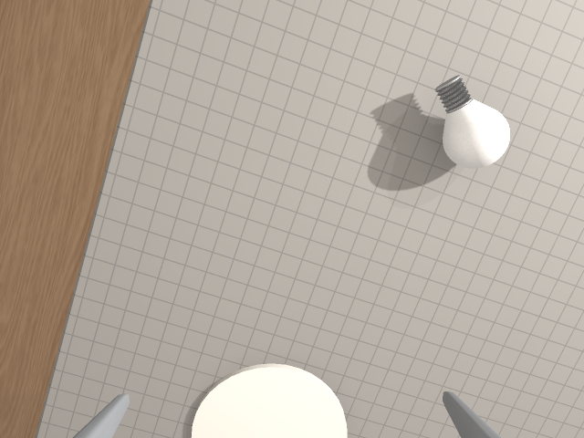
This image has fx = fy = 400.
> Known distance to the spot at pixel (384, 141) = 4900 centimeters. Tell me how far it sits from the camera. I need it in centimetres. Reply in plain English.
About 22 centimeters, going by the photo. Is 4900 centimeters a typo?
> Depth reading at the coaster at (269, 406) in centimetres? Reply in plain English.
About 25 centimeters.
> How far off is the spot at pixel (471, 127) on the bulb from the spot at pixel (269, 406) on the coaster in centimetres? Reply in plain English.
It comes to 20 centimeters.
